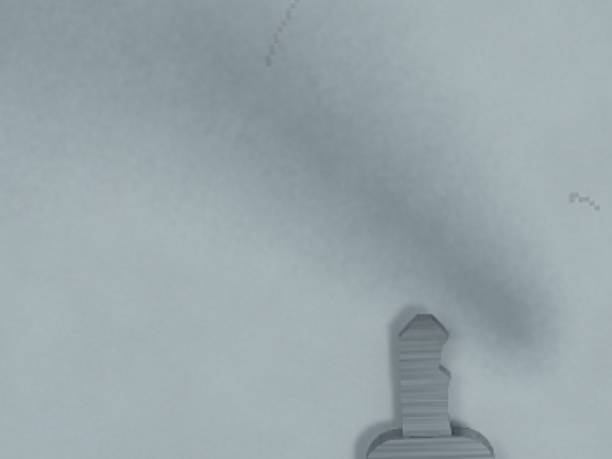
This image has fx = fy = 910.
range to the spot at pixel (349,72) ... 5.1 in
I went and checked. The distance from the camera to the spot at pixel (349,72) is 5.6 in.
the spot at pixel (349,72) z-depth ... 5.6 in
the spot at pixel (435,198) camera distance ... 5.7 in
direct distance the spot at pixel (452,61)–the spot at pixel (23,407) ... 3.8 in
